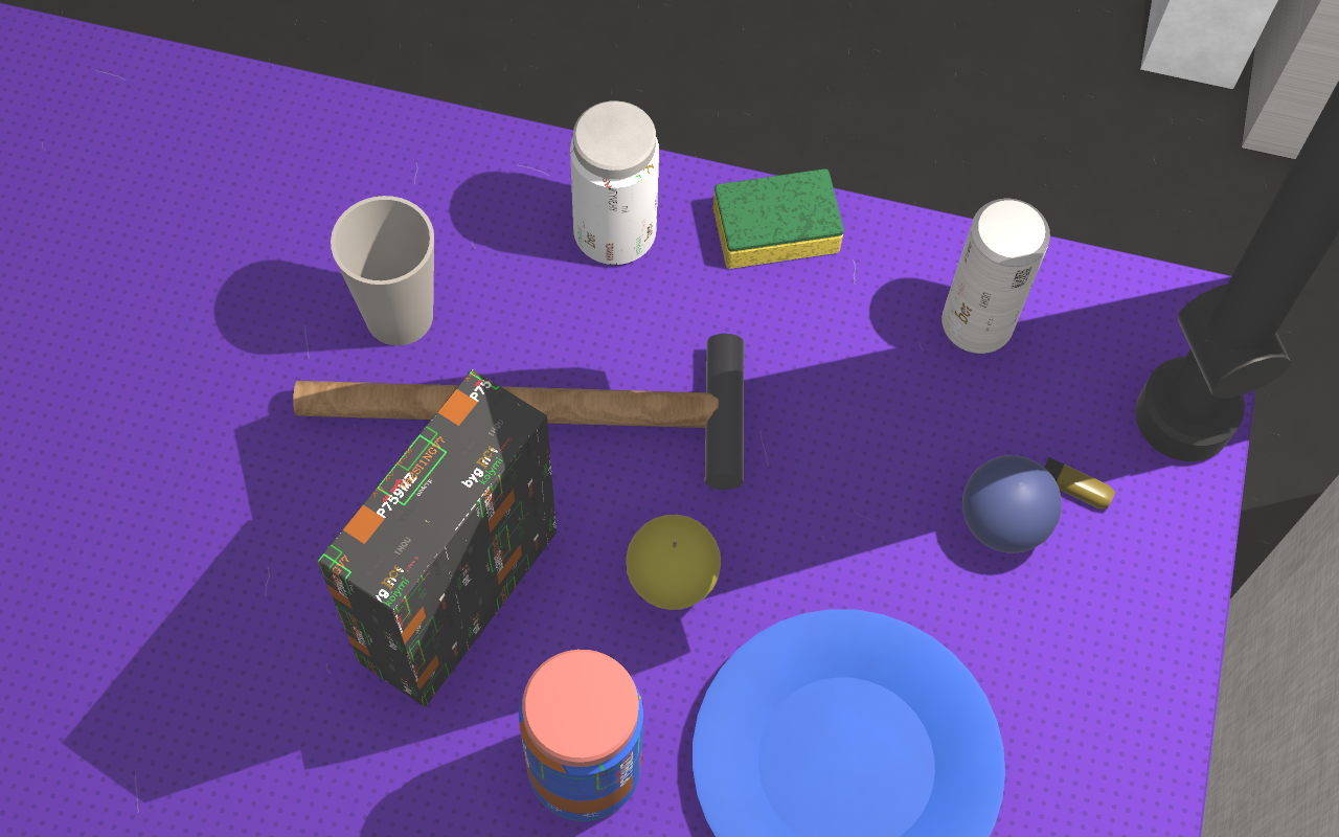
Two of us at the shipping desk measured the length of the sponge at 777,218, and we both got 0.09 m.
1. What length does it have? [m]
0.09
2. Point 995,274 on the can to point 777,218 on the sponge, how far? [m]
0.19
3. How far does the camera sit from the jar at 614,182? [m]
1.27
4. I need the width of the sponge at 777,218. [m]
0.06
